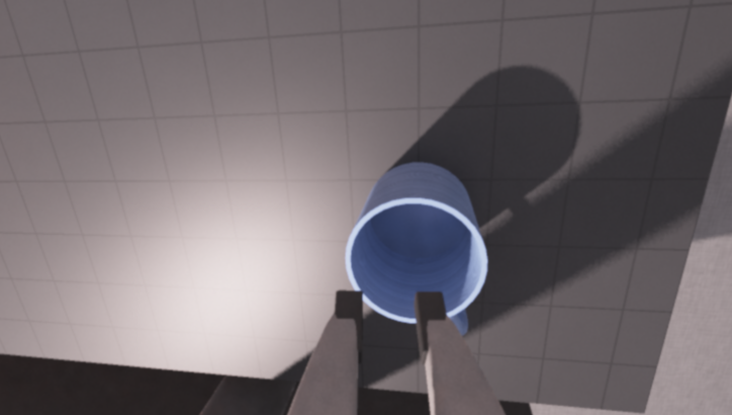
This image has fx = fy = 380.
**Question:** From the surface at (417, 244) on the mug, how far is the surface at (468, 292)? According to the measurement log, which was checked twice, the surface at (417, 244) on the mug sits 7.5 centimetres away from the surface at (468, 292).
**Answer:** Straight line: 7.5 centimetres.

